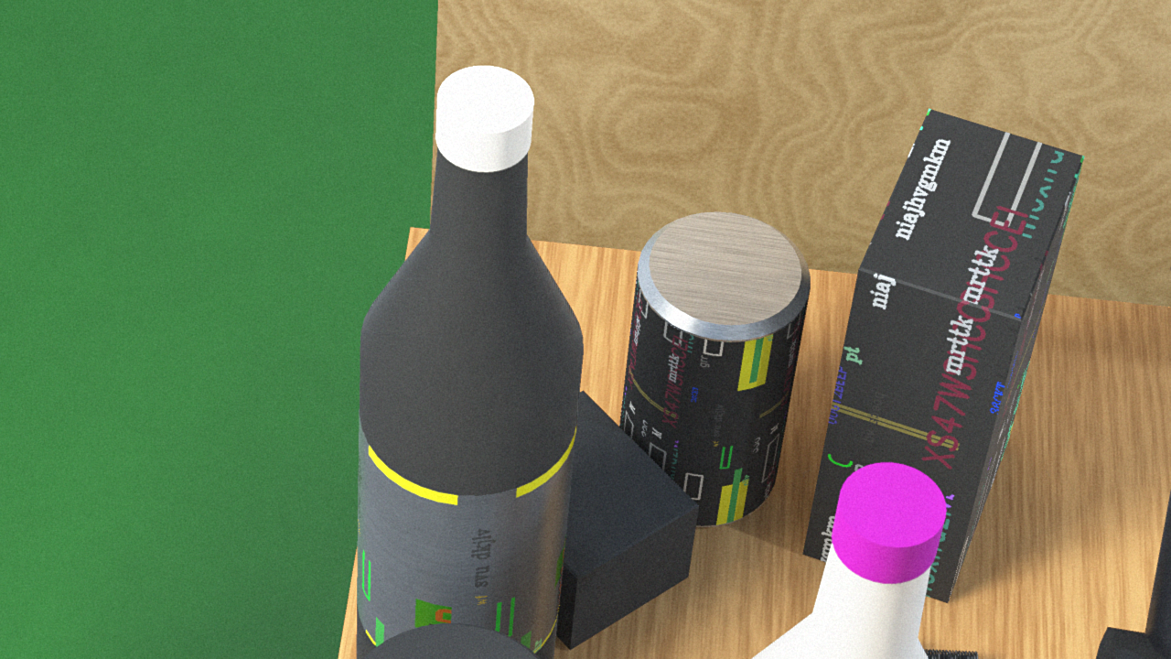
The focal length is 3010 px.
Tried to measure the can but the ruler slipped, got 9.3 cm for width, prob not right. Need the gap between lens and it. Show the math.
Real size ≈ 6.4 cm
Endpoints: (628, 354), (792, 383)
Apparent size = √((792 - 628)² + (383 - 354)²) = 167 px
Depth = focal length · real size / apparent size = 3010 · 6.4 / 167 = 115.4 cm
